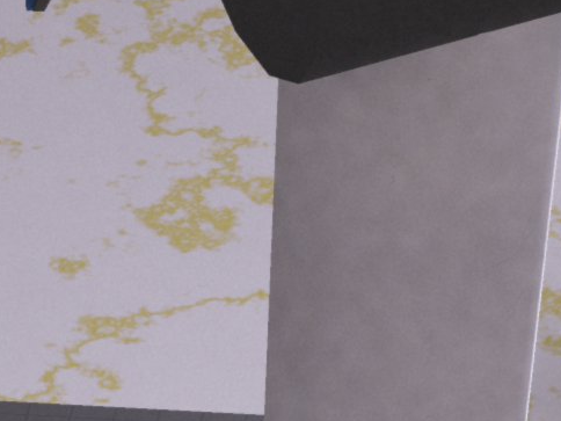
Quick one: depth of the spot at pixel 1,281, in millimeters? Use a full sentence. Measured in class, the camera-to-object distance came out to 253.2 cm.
The camera is separated from the spot at pixel 1,281 by 2532mm.
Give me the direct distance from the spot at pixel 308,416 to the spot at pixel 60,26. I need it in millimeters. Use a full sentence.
A string stretched from the spot at pixel 308,416 to the spot at pixel 60,26 would measure 2026mm.
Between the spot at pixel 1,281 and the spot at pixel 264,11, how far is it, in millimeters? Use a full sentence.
The Euclidean distance from the spot at pixel 264,11 to the spot at pixel 1,281 measures 1865mm.
